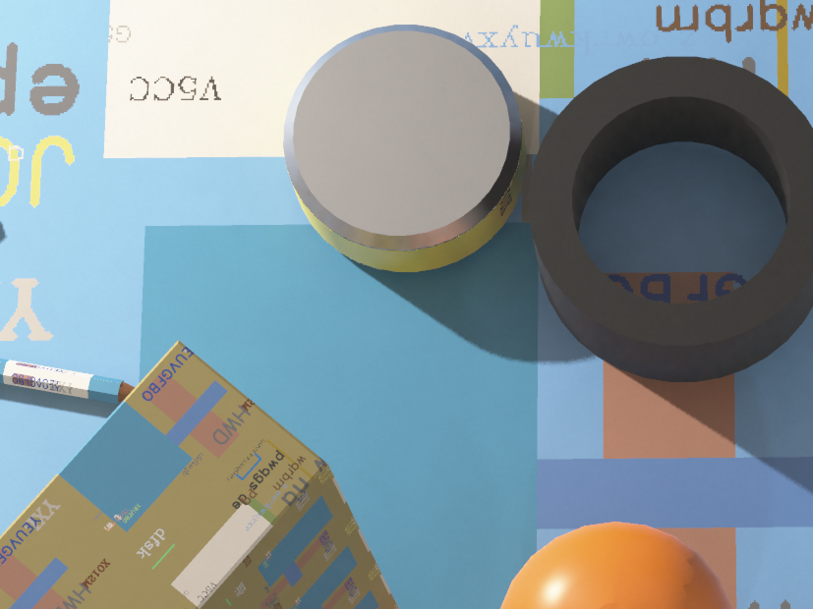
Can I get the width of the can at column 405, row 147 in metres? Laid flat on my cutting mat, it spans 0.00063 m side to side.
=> 0.00063 m can't be right. It looks like about 0.084 m.
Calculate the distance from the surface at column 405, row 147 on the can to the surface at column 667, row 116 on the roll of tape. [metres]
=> About 0.094 m
